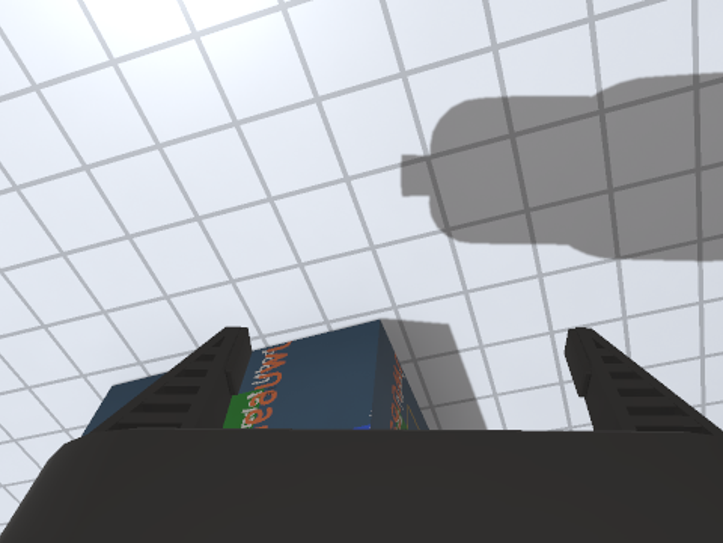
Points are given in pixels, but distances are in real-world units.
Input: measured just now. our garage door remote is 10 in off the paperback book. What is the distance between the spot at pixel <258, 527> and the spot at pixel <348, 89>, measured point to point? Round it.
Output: 7 in.
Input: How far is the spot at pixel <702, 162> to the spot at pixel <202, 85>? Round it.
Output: 7 in.
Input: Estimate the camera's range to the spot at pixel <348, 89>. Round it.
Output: 9 in.
